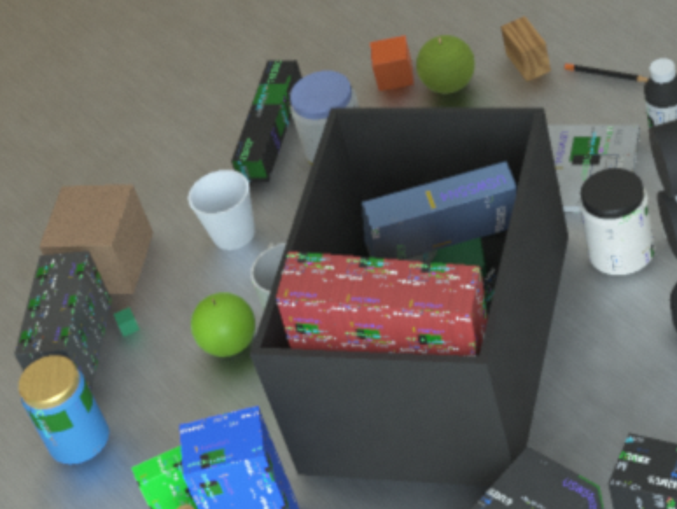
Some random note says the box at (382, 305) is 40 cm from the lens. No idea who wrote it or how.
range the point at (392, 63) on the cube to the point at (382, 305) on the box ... 70 cm
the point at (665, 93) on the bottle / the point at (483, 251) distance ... 30 cm
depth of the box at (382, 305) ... 192 cm
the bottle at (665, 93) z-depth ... 232 cm
